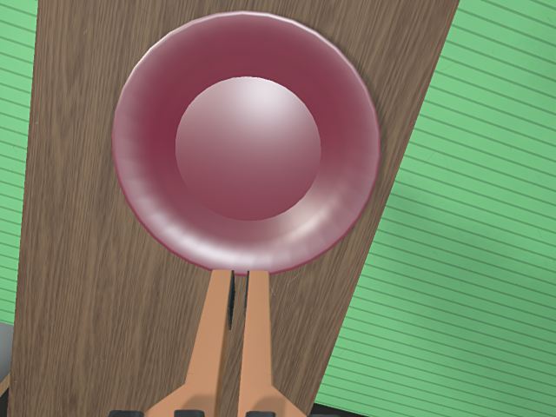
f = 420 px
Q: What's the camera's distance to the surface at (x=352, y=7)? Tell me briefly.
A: Roughly 30.5 cm from the viewpoint.
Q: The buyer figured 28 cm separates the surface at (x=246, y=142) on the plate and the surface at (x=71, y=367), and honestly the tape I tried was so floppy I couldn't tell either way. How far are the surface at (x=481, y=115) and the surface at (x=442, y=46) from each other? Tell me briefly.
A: Somewhere around 6.2 cm.
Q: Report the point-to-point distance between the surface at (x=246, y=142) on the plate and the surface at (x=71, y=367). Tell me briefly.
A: ~27.6 cm
